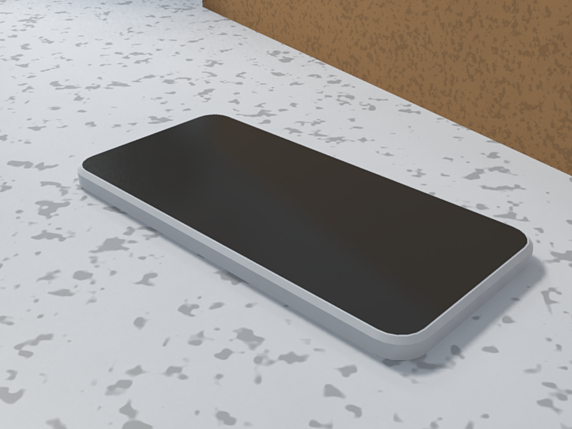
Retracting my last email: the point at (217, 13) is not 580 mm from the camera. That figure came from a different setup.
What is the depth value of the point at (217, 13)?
It's roughly 481 mm from the lens.

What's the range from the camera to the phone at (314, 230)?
It's roughly 226 mm from the lens.

